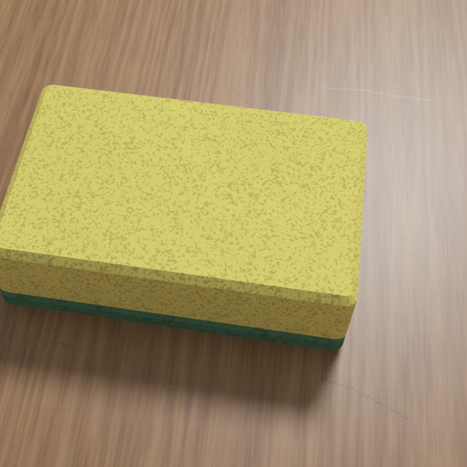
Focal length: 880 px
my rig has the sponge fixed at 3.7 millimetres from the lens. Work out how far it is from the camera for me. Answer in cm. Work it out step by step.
3.7 millimetres can't be right, so I'll go by the picture.
Physical size ≈ 10.1 cm
Edge pixels: (8, 187), (361, 238)
Apparent size = √((361 - 8)² + (238 - 187)²) = 357 px
Depth = focal length × physical size / apparent size = 880 × 10.1 / 357 = 24.9 cm
